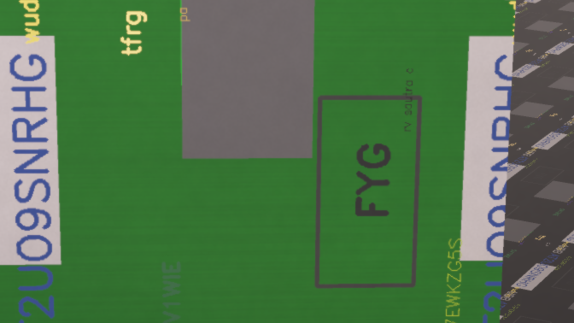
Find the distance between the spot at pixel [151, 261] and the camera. 516 mm
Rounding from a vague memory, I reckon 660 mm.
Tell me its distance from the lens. 516 mm
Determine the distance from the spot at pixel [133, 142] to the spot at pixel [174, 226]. 27 mm
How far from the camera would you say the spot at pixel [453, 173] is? 512 mm
